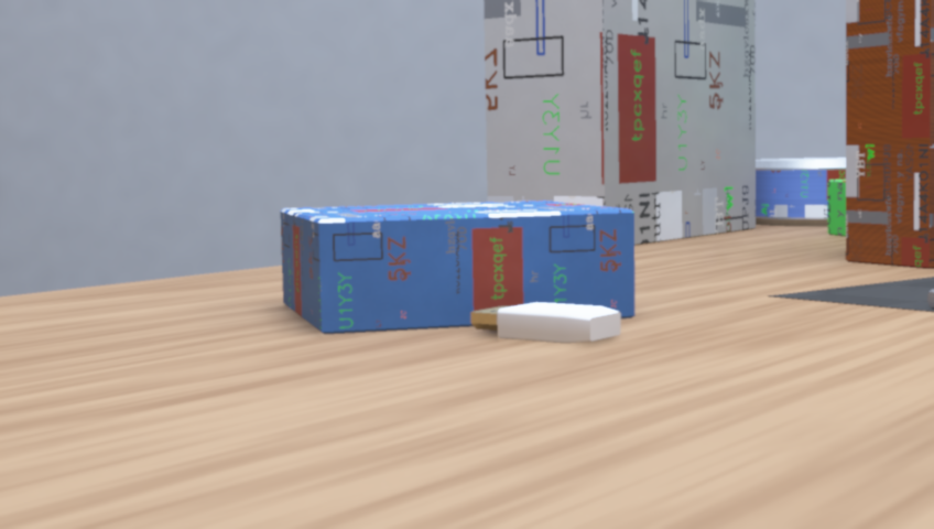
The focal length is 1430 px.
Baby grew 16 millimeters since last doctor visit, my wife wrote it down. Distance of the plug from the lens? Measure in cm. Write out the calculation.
True size ~ 3.7 cm
Edges: (470, 318), (621, 327)
Apparent size = sqrt((621 - 470)**2 + (327 - 318)**2) = 151 px
Depth = focal length * true size / apparent size = 1430 * 3.7 / 151 = 35.0 cm
